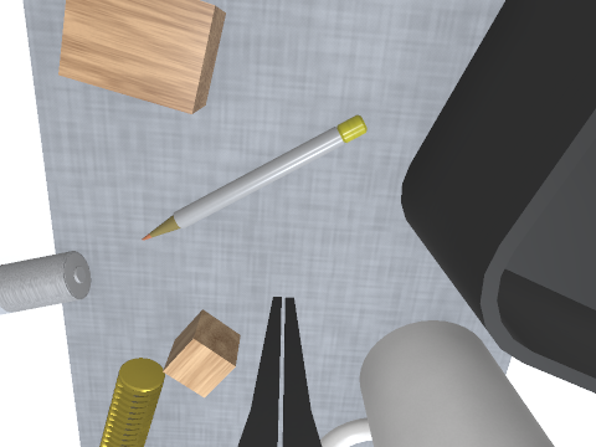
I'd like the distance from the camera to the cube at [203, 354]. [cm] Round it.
19 centimetres
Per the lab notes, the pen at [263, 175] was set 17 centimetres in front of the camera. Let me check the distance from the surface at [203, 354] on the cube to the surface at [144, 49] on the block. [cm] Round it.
12 centimetres
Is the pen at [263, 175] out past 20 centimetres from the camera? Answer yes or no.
No
